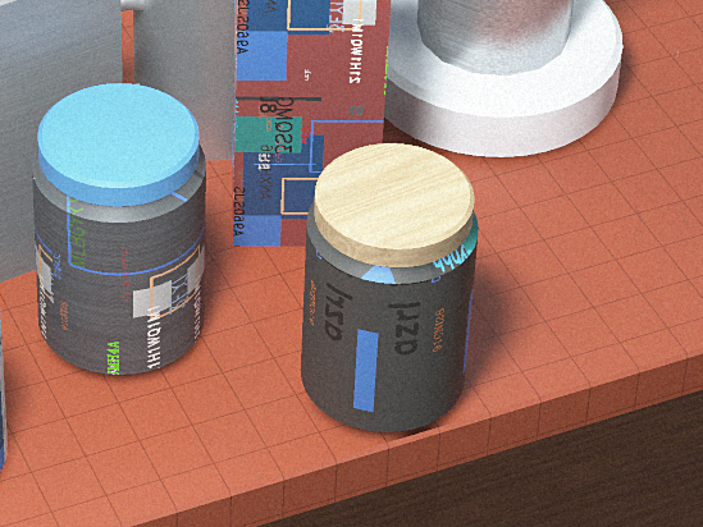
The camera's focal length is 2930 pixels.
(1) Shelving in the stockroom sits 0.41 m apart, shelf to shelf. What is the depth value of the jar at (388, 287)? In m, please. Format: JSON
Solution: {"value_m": 1.31}
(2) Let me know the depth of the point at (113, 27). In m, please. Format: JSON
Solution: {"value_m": 1.38}
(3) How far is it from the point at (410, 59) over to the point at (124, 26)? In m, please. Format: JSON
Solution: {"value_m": 0.17}
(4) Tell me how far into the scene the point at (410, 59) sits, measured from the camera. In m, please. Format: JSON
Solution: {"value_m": 1.53}
